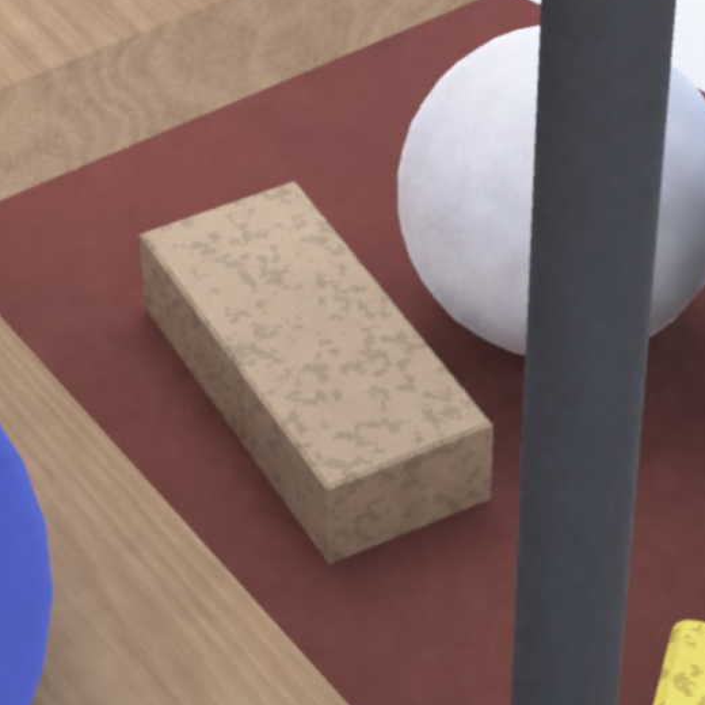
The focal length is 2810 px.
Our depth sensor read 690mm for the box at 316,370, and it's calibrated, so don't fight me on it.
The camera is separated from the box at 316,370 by 690mm.
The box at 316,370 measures 51mm across.
